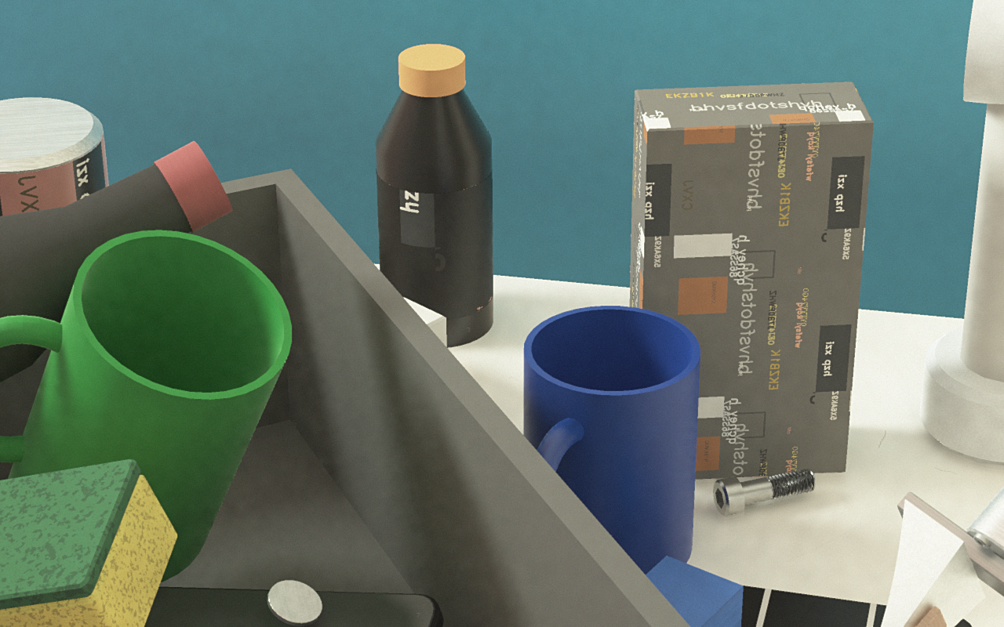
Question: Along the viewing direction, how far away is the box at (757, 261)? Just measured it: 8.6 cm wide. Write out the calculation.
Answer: Real size ≈ 8.6 cm, as given
Edge pixels: (630, 277), (859, 282)
Apparent size = √((859 - 630)² + (282 - 277)²) = 229 px
Focal length ≈ 2310 px
Depth = focal length × real size / apparent size = 2310 × 8.6 / 229 = 86.8 cm
